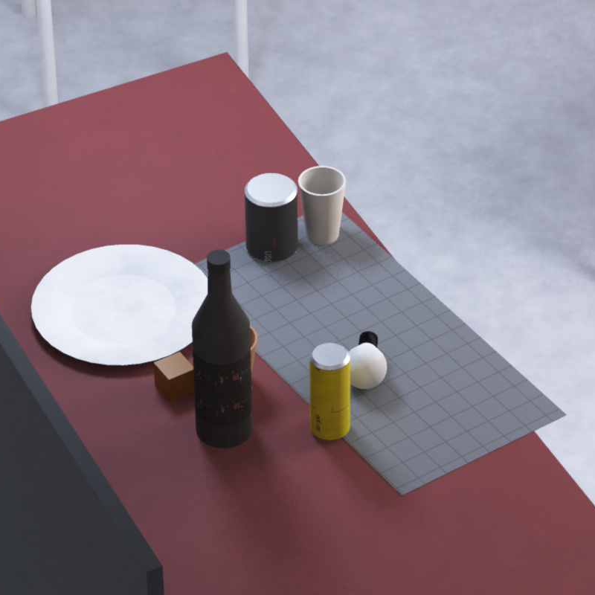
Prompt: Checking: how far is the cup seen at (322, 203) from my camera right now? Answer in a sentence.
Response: It's about 447 centimeters away.

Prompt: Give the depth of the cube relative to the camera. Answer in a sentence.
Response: I'd estimate 428 centimeters.

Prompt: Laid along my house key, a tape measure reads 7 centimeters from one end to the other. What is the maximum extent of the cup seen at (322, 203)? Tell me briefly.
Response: close to 11 centimeters

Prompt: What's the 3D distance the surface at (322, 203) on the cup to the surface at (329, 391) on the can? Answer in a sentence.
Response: The distance is about 40 centimeters.

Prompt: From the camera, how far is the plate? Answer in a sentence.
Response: Its depth is about 445 centimeters.

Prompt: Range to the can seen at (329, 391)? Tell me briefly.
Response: 417 centimeters, roughly.

